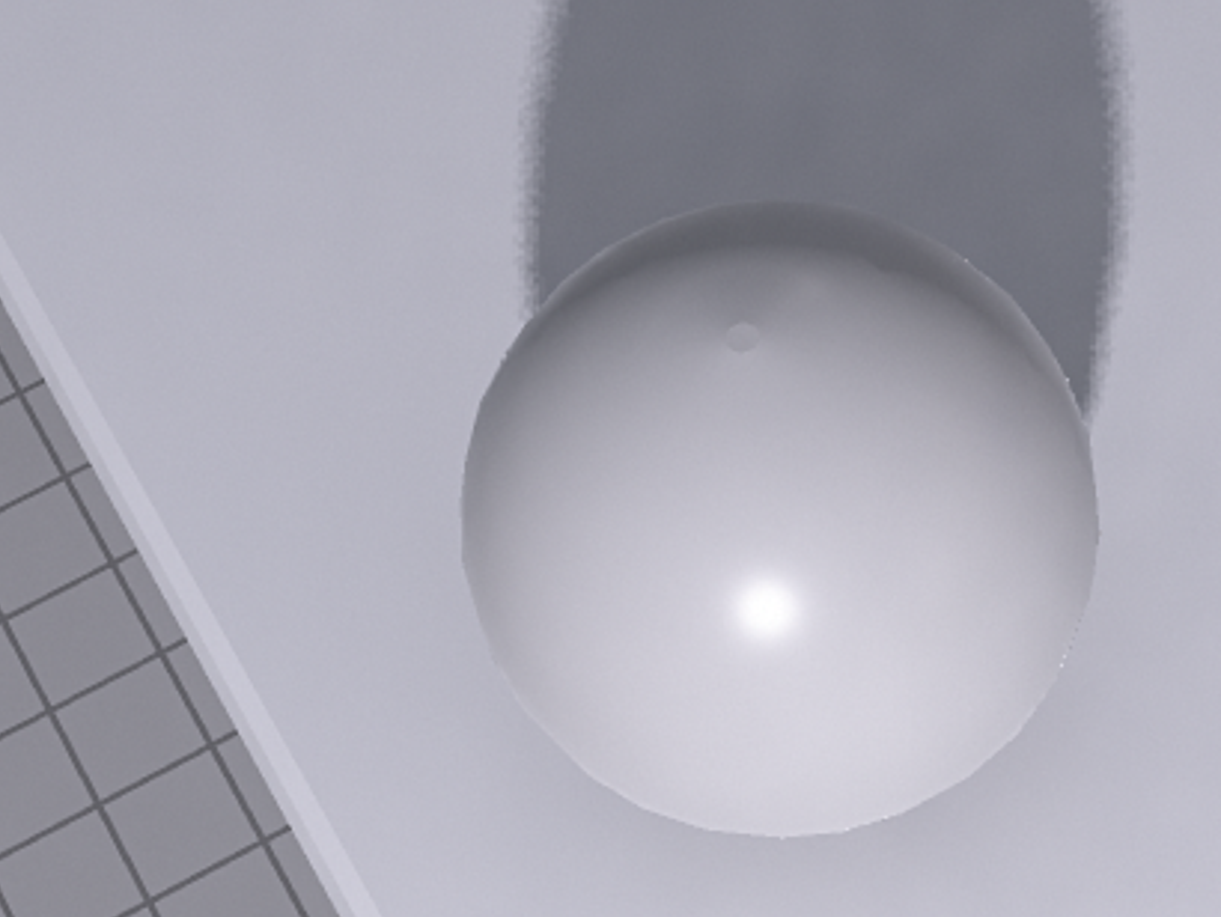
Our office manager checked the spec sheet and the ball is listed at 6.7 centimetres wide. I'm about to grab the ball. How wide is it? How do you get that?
Physical size = 6.7 cm (as stated)
No estimate is needed, so the answer is 6.7 cm.
